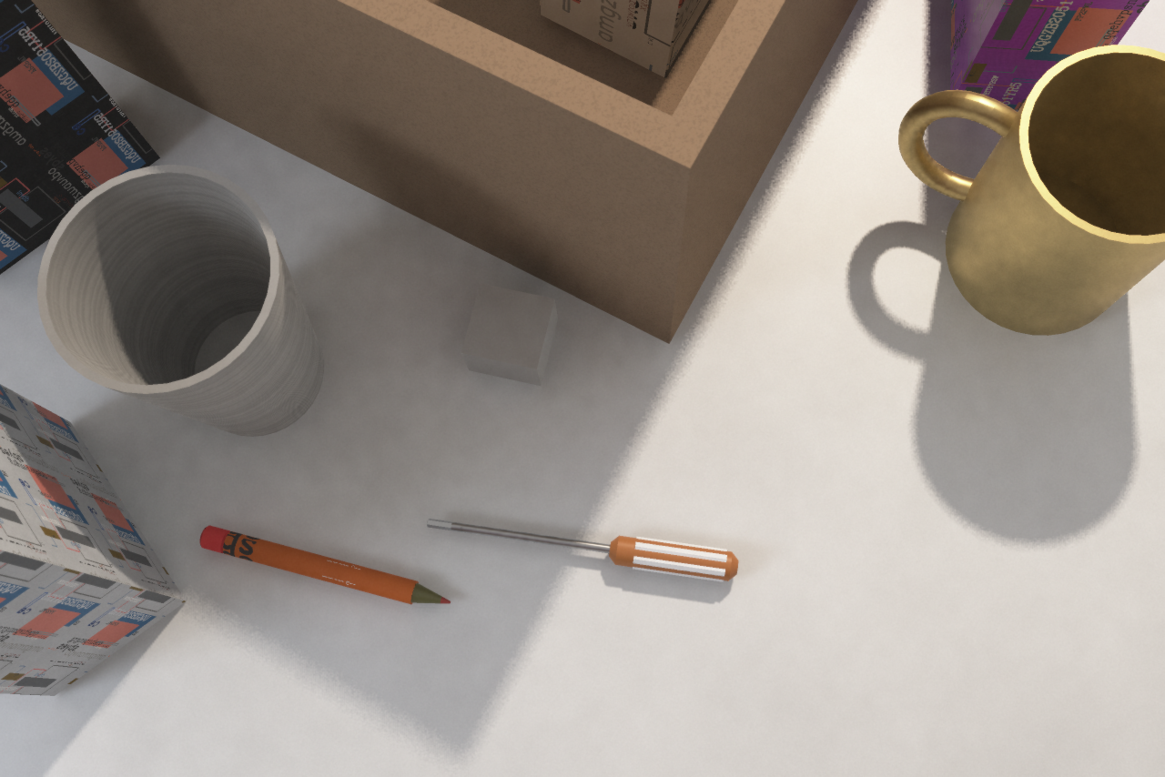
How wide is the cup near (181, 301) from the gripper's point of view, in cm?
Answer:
~10.5 cm
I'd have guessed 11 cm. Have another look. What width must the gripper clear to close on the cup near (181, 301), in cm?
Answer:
~10.5 cm
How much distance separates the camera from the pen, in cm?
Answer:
~48.6 cm
